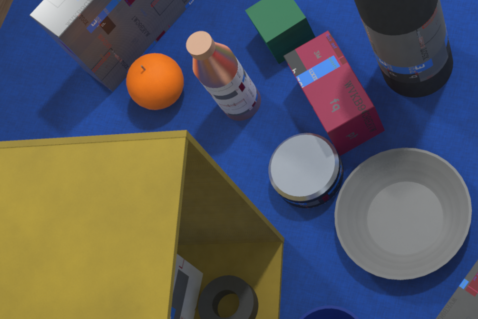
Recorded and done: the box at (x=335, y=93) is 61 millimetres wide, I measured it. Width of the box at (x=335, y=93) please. 61 millimetres
